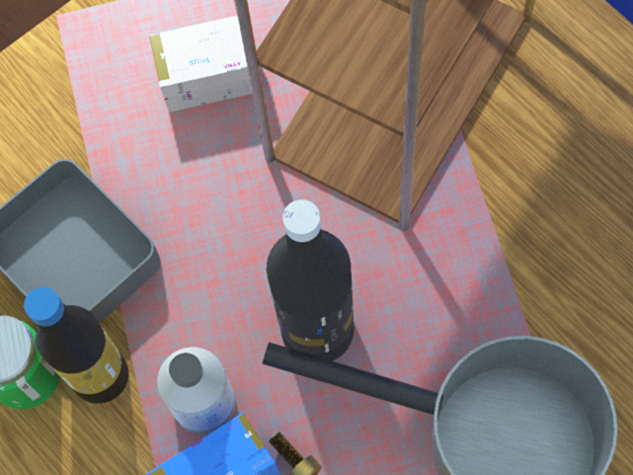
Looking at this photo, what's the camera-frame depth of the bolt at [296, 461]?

117.5 centimeters.

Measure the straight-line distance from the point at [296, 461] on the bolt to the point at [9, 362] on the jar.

About 29.2 centimeters.

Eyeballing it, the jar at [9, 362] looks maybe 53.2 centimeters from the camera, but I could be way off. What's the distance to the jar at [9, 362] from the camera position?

It's about 114.2 centimeters away.

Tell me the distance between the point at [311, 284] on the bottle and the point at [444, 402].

approx 23.6 centimeters

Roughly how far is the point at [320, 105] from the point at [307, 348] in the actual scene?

My estimate is 29.9 centimeters.

